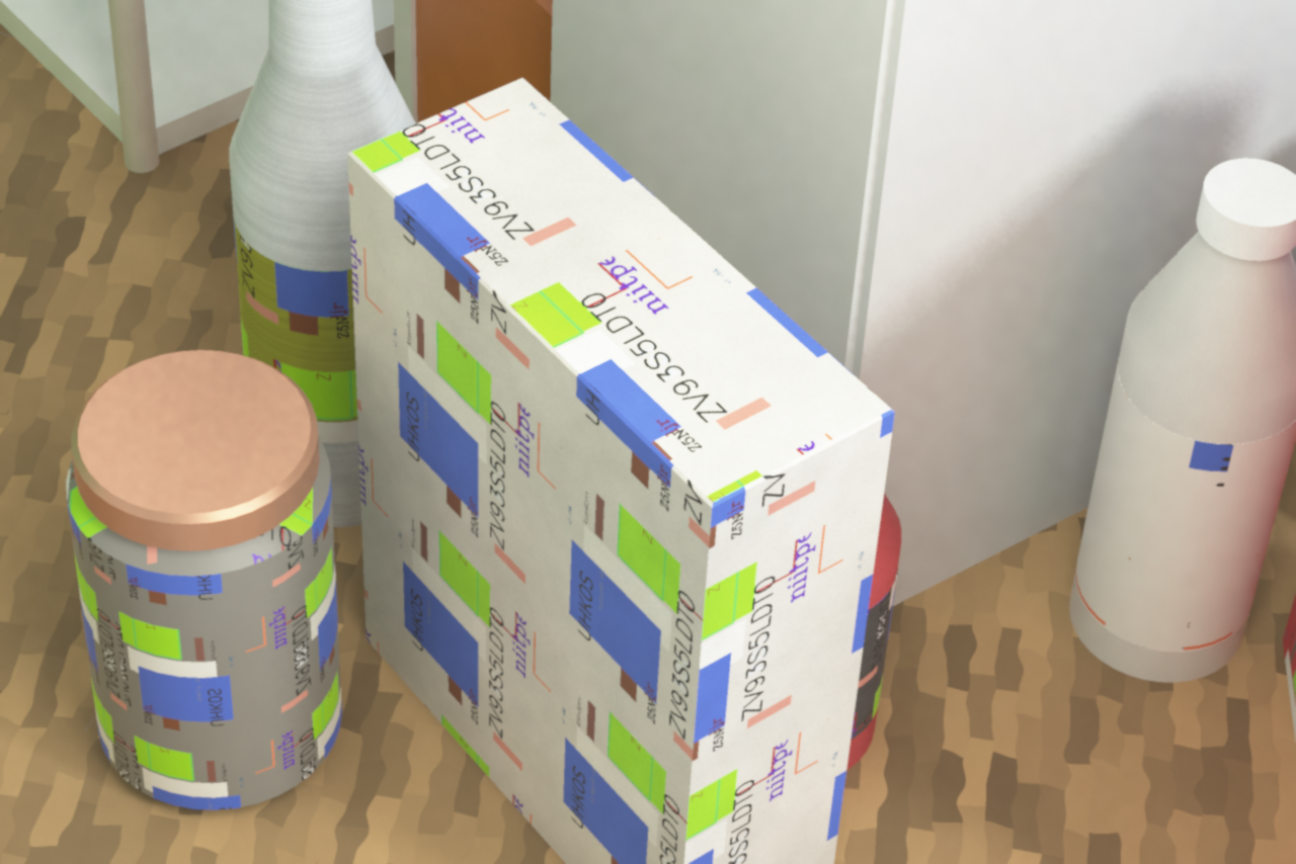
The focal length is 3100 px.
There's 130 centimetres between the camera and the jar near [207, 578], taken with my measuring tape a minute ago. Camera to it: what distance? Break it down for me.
Distance from the camera = 130.0 cm, as given
No estimate is needed, so the answer is 130.0 cm.
